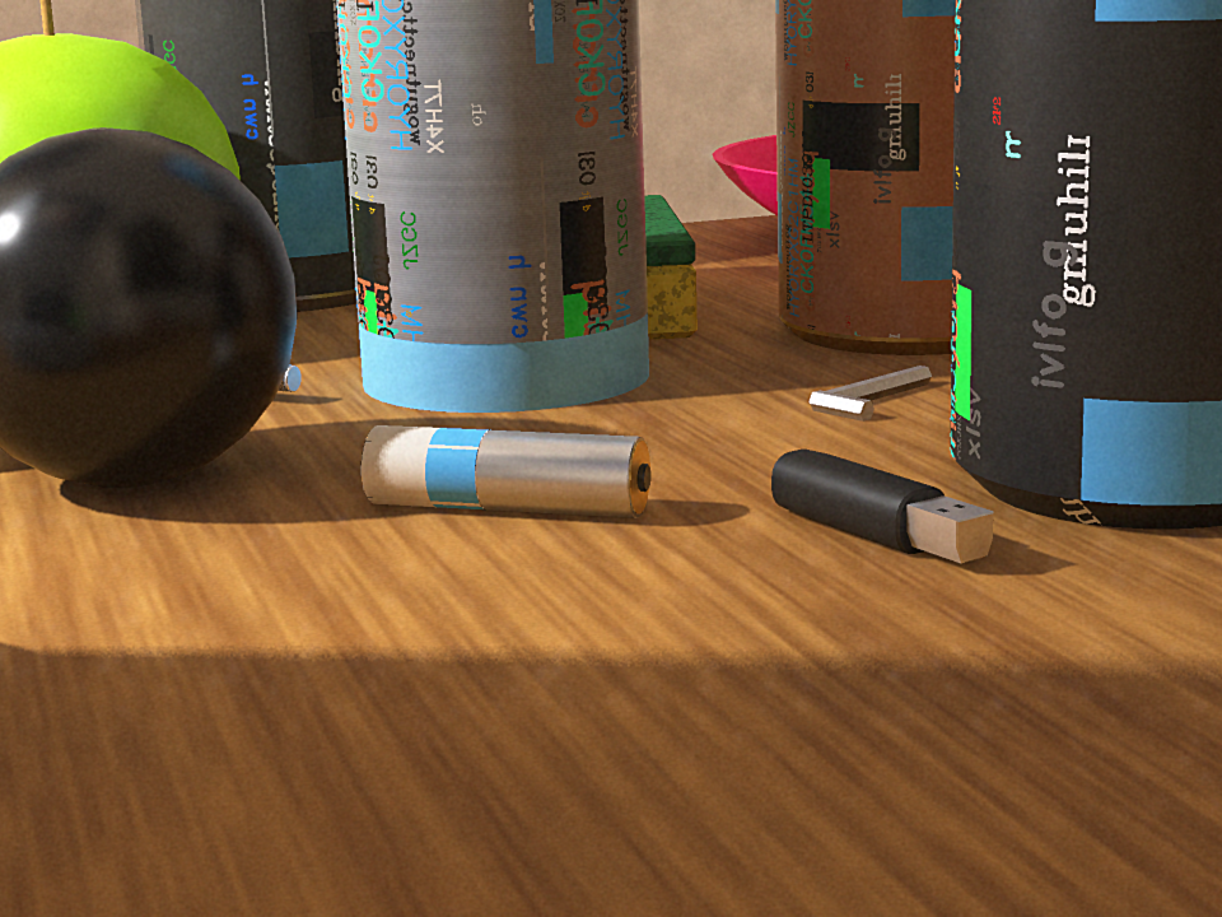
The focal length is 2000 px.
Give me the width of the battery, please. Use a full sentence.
The width of the battery is 1.4 centimeters.
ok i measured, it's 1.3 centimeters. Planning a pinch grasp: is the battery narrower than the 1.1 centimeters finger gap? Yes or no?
No
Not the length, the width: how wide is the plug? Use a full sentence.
In reality, the plug is 1.1 centimeters wide.
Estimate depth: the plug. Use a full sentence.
The camera sees the plug at a depth of 30.6 centimeters.
